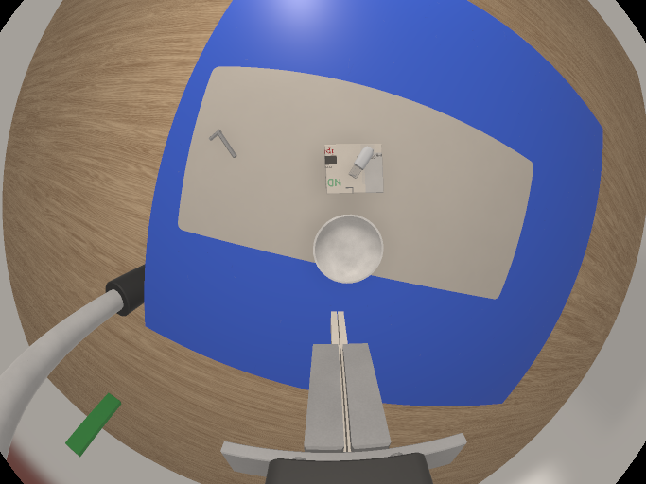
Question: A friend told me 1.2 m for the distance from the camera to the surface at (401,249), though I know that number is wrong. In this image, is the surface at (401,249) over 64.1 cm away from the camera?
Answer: Nope.

